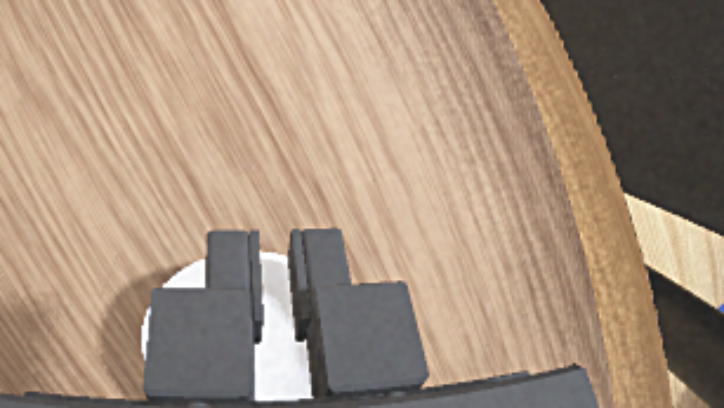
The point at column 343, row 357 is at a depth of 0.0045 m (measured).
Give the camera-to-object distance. That 0.0045 m doesn't fit this picture. I'd estimate 0.098 m.
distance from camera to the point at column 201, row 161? 0.224 m.
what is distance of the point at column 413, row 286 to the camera 0.259 m.
